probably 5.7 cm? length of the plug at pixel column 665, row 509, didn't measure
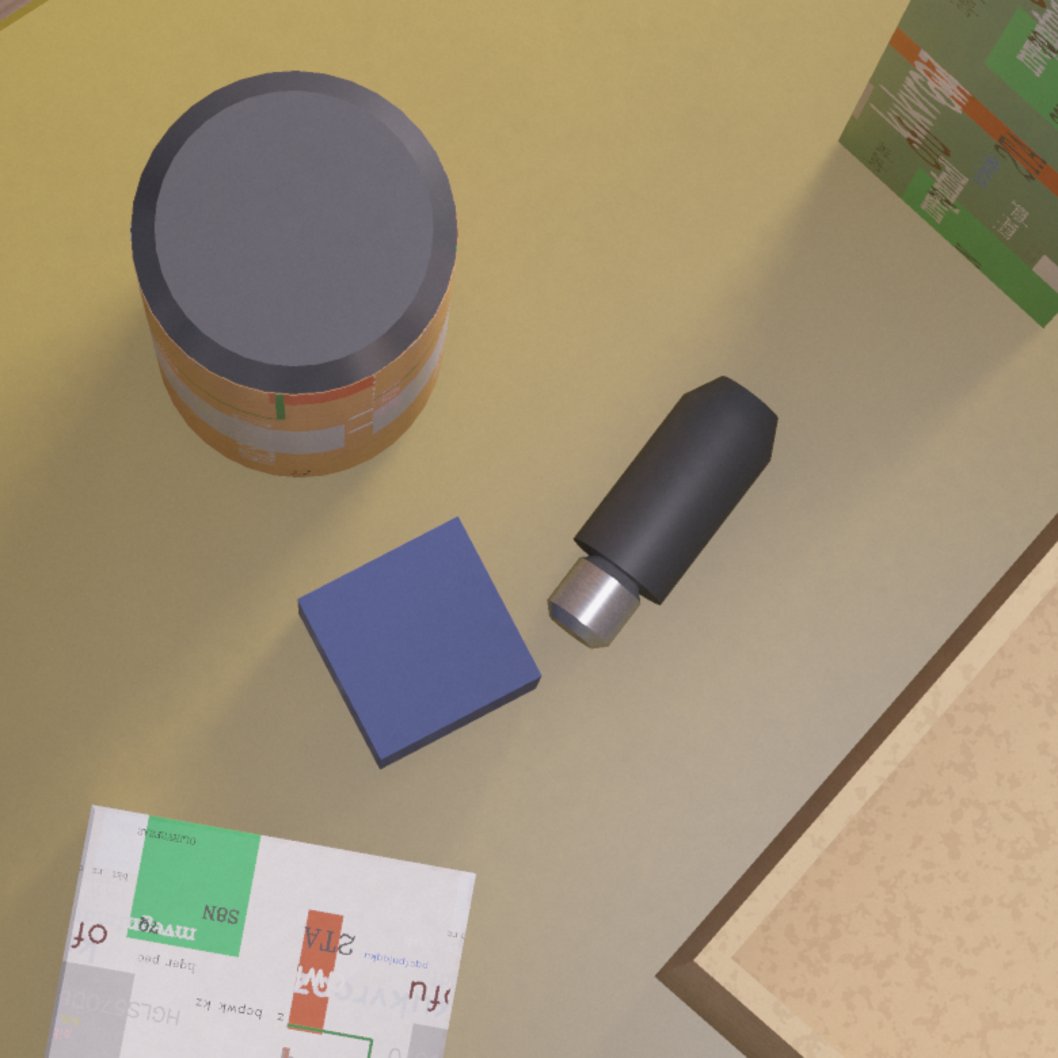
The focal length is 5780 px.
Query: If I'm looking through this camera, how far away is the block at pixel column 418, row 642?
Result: 103 cm
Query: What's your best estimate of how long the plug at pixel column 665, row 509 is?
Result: 5.5 cm
